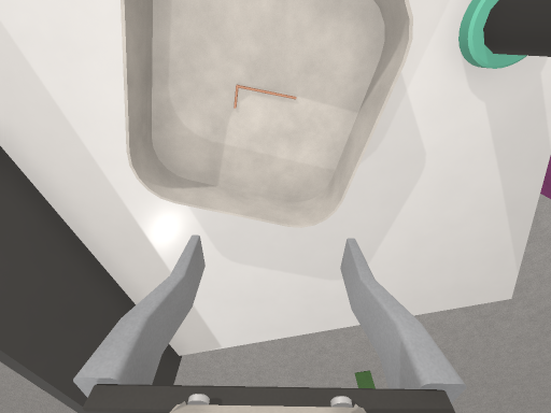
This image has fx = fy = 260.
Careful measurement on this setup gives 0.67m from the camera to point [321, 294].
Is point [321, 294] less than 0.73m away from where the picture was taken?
yes
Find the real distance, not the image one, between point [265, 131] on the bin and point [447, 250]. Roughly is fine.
0.49m
